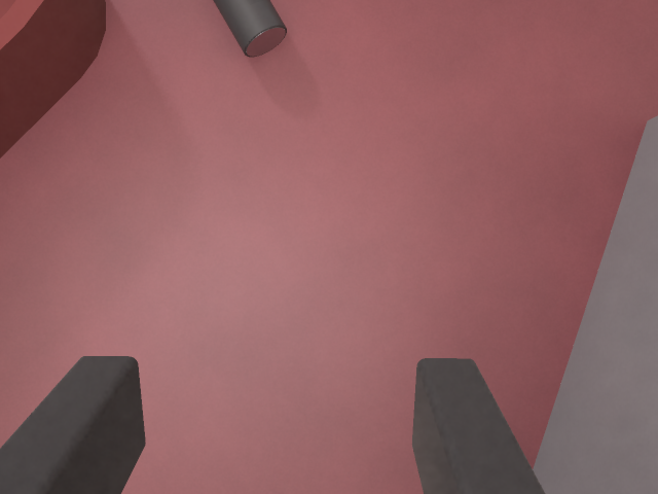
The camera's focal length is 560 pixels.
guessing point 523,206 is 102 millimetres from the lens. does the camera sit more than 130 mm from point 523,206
Yes.

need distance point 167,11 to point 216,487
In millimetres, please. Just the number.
180

